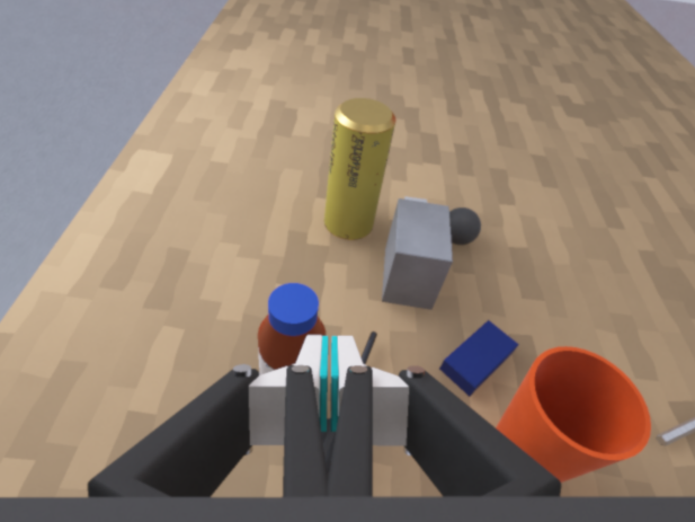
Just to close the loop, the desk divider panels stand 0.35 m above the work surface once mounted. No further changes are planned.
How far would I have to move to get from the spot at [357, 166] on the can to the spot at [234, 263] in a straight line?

~0.149 m.

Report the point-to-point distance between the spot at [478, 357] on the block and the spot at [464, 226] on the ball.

~0.143 m.

